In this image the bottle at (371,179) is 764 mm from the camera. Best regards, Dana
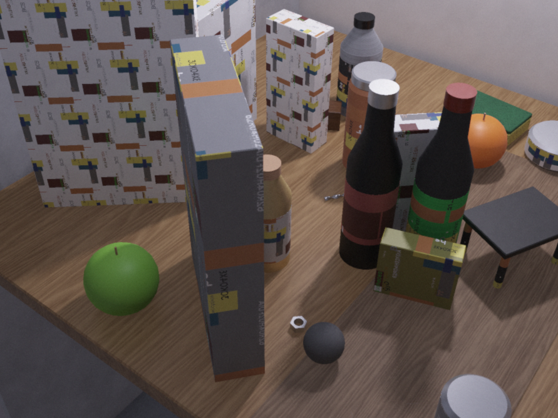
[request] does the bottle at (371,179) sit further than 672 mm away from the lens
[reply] Yes
